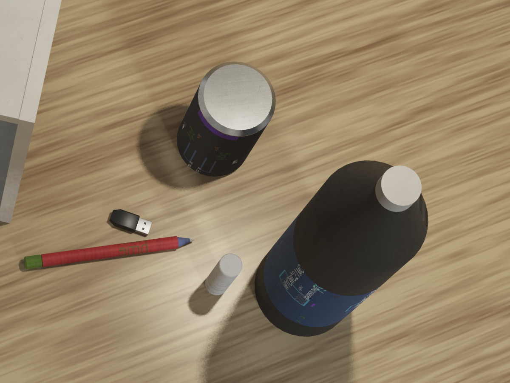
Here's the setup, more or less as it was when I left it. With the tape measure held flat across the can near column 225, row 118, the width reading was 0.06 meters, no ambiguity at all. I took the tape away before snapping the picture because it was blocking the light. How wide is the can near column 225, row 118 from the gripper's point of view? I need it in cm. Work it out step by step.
Physical size = 6.0 cm (from the question)
No estimate is needed, so the answer is 6.0 cm.
